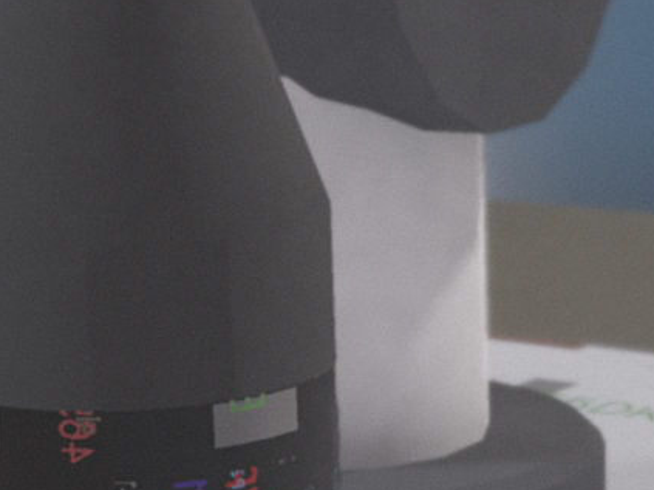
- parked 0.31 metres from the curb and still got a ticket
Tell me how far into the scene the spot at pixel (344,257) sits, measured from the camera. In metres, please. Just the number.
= 0.612
